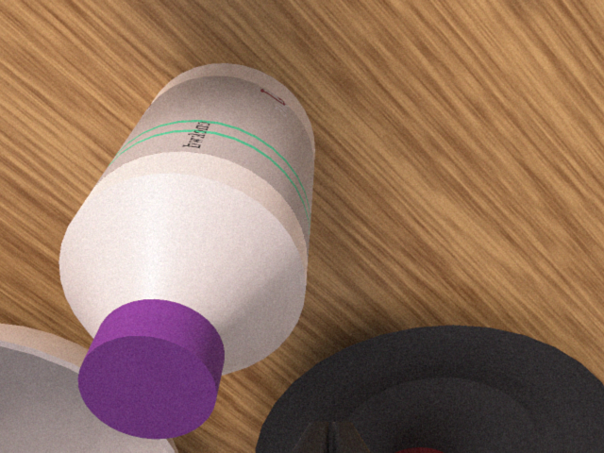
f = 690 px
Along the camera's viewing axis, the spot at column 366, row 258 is 29 cm out.
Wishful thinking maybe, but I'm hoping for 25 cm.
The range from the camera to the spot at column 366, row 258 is 29 cm.
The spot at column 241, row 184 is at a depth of 18 cm.
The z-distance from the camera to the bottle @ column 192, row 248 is 16 cm.
